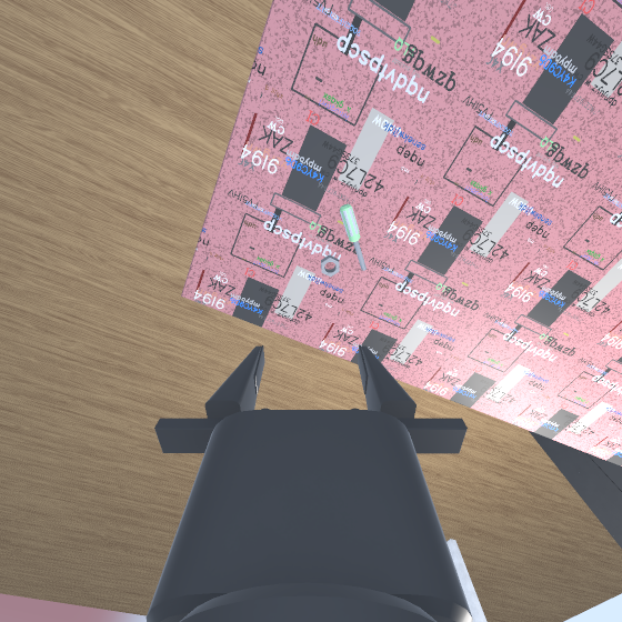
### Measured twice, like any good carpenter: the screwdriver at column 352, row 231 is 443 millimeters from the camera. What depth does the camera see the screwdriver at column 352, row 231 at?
443 millimeters

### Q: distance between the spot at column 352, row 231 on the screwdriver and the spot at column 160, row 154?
1193 millimeters

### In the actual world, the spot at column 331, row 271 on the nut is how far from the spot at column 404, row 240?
121 millimeters

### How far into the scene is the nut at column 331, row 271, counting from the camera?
480 millimeters

